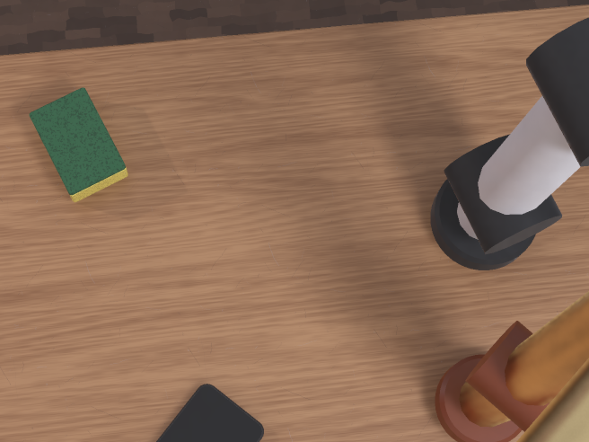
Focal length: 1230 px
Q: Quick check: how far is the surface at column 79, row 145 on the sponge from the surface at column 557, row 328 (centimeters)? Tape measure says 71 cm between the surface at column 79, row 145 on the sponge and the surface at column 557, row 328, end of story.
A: 71 cm
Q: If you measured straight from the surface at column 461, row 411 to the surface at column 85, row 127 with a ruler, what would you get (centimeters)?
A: 58.9 cm
